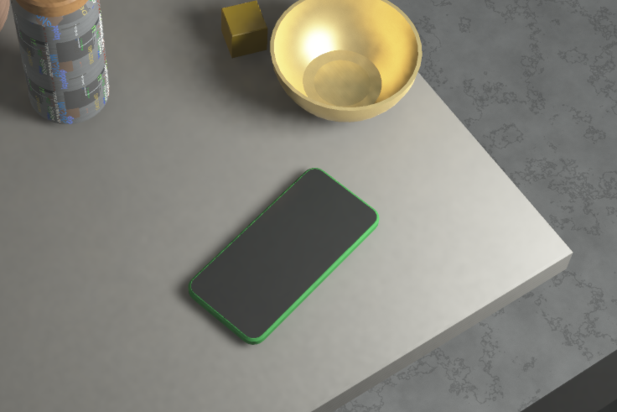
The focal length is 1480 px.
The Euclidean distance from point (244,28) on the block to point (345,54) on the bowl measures 87 millimetres.
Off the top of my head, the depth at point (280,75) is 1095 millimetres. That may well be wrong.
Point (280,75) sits 1140 millimetres from the camera.
